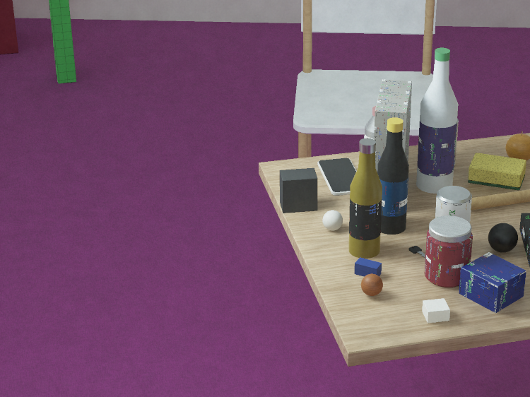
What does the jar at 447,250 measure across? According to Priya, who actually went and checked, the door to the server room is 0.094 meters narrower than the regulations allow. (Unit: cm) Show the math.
Distance ~ 229.2 cm
Edges: (426, 250), (470, 252)
Span in pixels = sqrt((470 - 426)**2 + (252 - 250)**2) = 44 px
Focal length ~ 1270 px
True span = distance * span in pixels / focal length = 229.2 * 44 / 1270 = 7.9 cm
